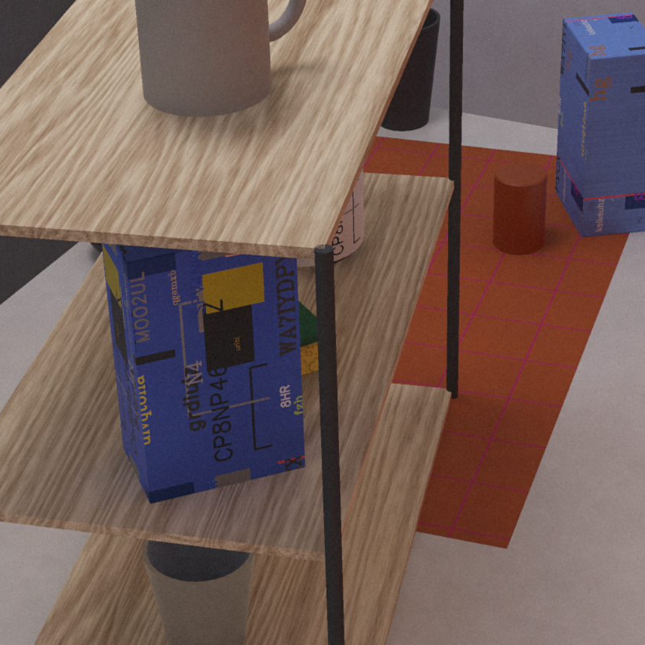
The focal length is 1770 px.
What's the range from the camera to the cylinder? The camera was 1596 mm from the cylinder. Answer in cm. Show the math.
Depth = 159.6 cm, as given
There's nothing to calculate: the depth is 159.6 cm.
